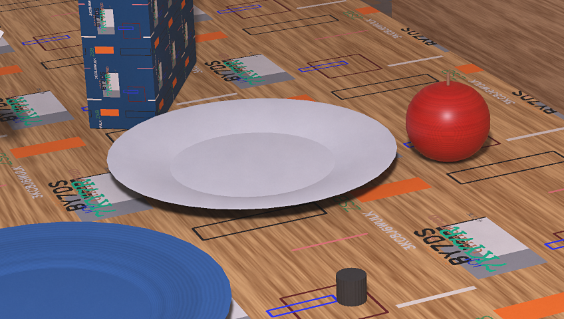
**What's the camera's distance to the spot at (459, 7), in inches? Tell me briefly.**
67.3 in or so.

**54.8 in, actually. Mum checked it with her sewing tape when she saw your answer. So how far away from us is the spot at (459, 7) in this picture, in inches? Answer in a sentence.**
I'll go with the given 54.8 in.

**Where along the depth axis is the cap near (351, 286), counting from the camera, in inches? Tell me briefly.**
Depth: 30 in.

